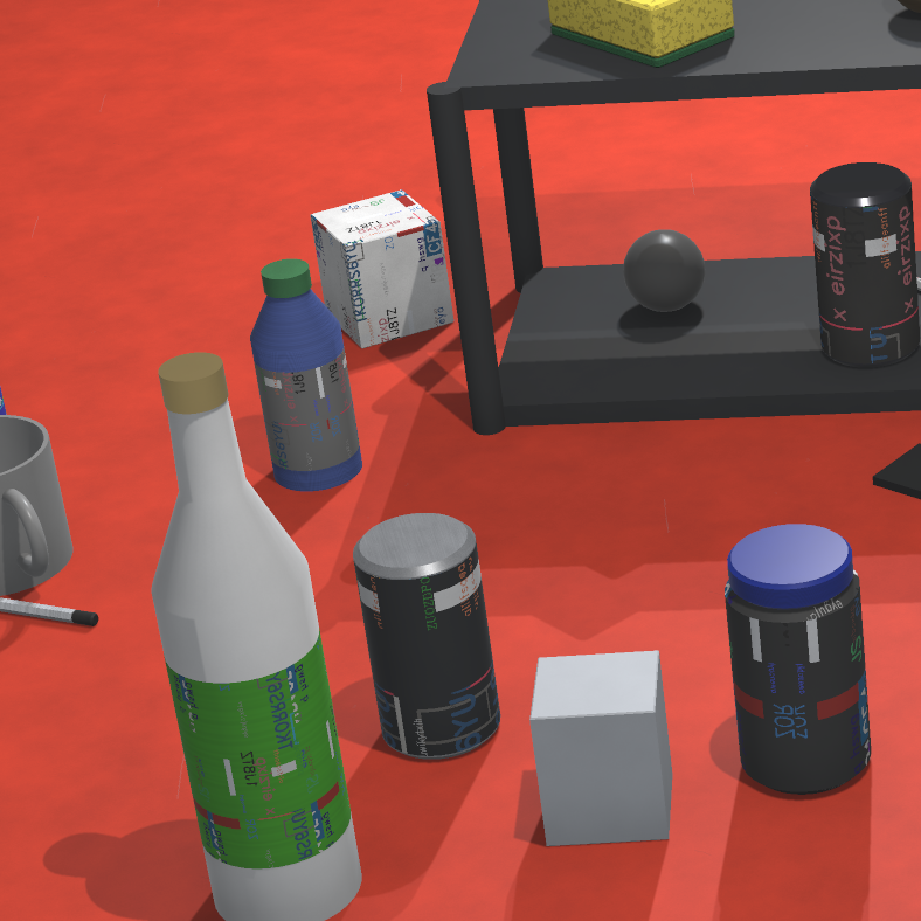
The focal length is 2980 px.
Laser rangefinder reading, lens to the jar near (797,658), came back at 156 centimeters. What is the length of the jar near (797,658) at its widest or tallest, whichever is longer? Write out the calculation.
Depth = 156.0 cm (given)
Edges: (787, 525), (806, 793)
Size in pixels = sqrt((806 - 787)**2 + (793 - 525)**2) = 269 px
True size = depth * size in pixels / focal length = 156.0 * 269 / 2980 = 14.1 cm
